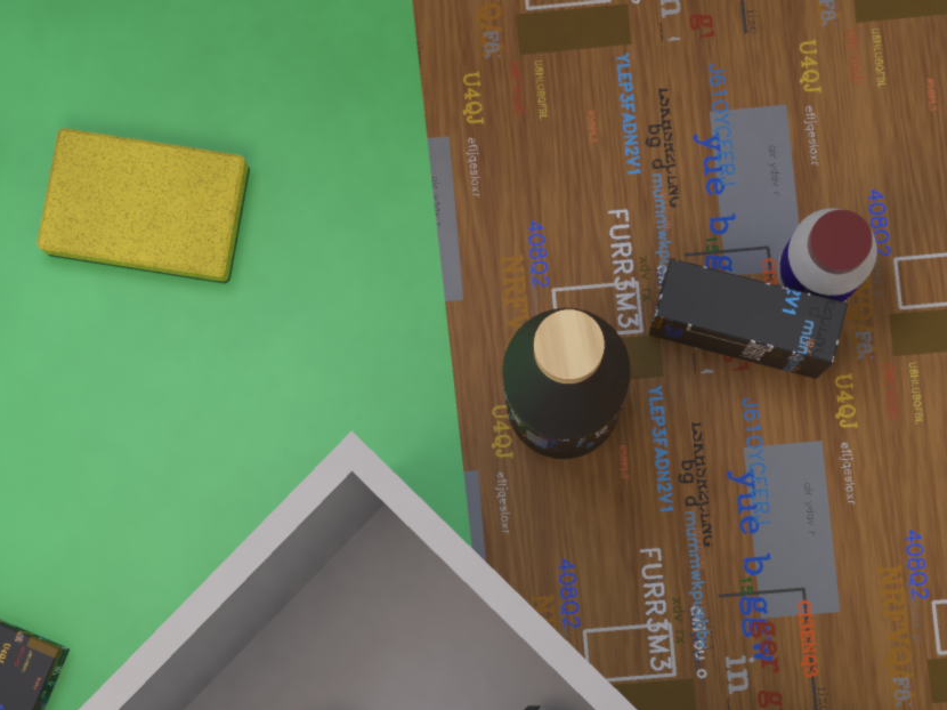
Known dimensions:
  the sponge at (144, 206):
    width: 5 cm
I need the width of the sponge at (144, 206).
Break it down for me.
True size = 5.0 cm (given)
Answer: 5.0 cm
